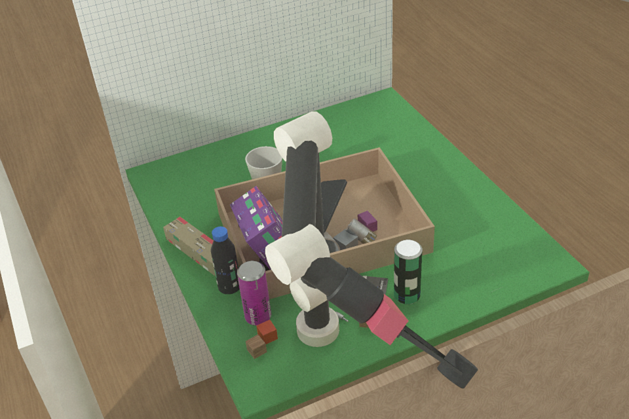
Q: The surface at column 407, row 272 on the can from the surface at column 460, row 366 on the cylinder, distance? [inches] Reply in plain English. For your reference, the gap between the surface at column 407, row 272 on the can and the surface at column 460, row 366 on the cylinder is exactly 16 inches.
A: From what you told me, 16 inches.
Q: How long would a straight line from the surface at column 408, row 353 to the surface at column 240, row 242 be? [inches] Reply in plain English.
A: It comes to 18.7 inches.
